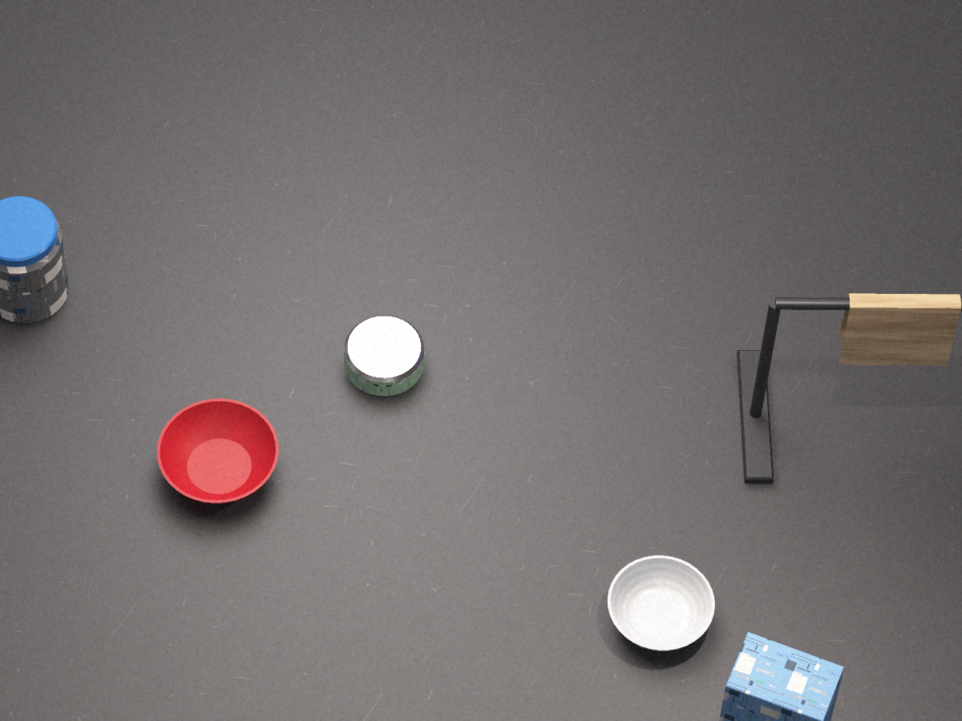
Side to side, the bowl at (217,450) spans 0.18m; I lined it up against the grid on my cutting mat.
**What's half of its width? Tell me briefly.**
Going by the figure you gave, it's 0.09m.

